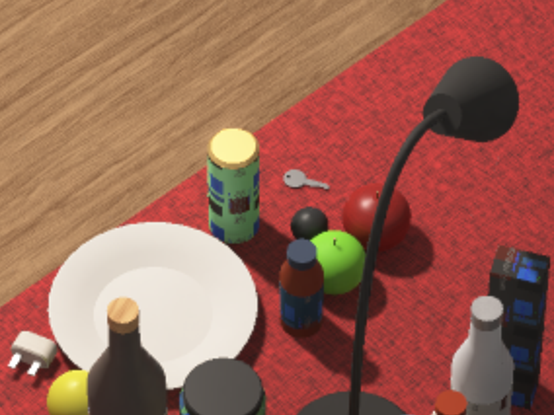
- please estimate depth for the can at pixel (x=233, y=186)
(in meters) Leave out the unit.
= 3.99
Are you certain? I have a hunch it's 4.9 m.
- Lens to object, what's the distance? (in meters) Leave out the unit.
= 3.99
